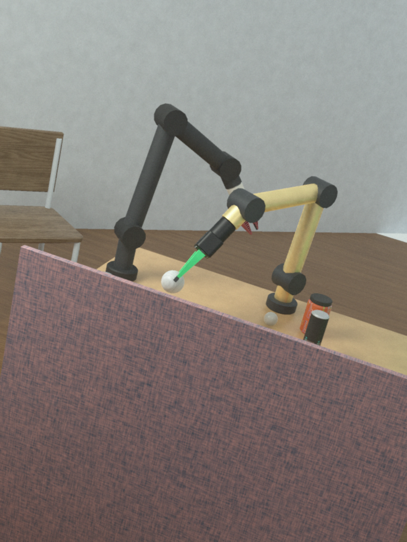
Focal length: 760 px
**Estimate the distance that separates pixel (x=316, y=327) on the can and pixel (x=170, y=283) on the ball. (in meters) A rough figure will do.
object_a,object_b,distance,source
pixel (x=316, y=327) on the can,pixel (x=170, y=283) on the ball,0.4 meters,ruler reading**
0.4 meters.

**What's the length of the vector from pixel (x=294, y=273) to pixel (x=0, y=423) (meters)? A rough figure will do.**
0.9 meters.

